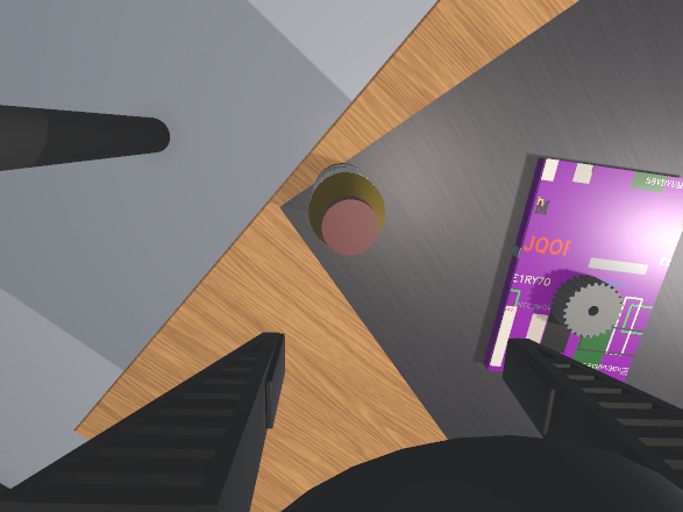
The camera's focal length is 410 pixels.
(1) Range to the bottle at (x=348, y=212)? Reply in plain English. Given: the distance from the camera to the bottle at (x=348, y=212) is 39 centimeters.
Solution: That's given as 39 centimeters.
